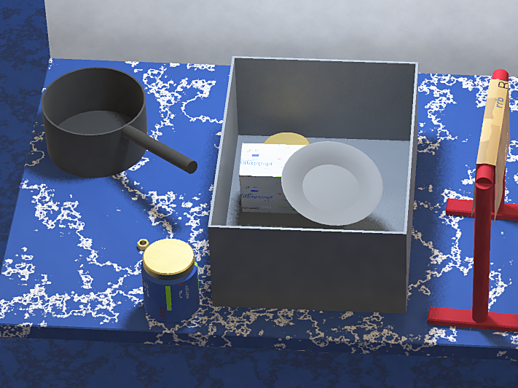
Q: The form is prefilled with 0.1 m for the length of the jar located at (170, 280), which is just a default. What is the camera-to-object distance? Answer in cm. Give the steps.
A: Physical span ≈ 12.9 cm
Edges: (167, 238), (173, 322)
Apparent span = sqrt((173 - 167)^2 + (322 - 238)^2) = 84 px
Focal length ≈ 2930 px
Depth = focal length * physical span / apparent span = 2930 * 12.9 / 84 = 450.0 cm
